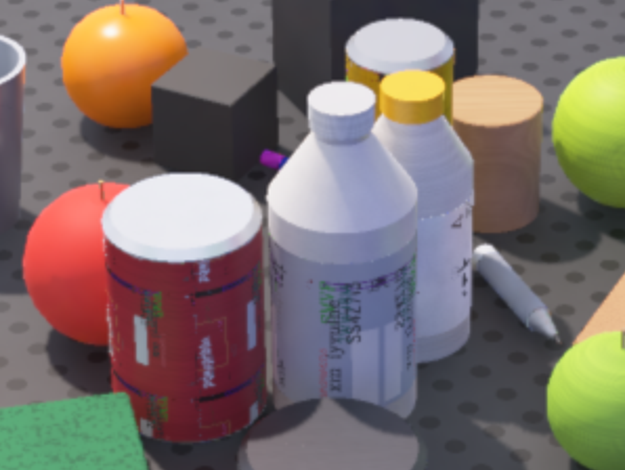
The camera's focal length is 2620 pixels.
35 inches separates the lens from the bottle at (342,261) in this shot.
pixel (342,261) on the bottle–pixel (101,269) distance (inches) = 4
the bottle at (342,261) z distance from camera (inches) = 35
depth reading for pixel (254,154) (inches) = 43
